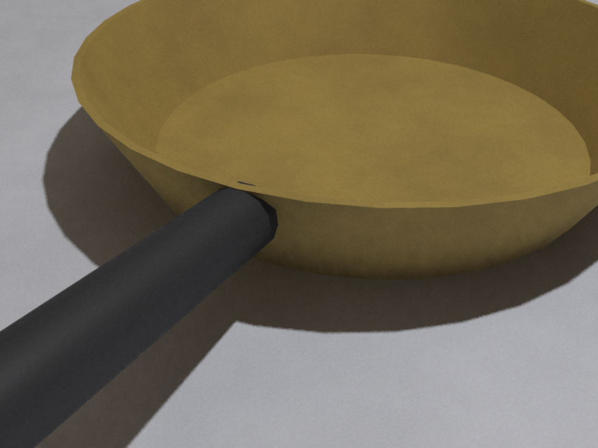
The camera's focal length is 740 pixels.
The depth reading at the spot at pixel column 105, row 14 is 466 mm.
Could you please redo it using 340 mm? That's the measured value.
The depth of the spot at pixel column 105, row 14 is 340 mm.
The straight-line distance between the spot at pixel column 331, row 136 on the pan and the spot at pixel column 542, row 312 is 93 mm.
